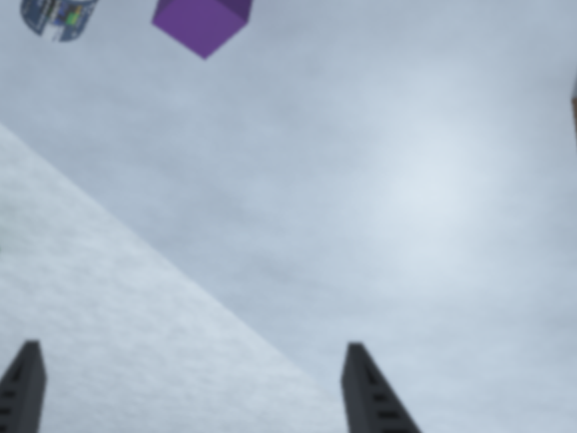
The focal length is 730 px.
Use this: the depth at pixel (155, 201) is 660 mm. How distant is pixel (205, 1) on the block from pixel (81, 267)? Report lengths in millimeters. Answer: 2211
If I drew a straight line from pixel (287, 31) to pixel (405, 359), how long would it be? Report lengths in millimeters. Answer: 493
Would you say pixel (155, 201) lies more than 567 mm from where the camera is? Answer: yep
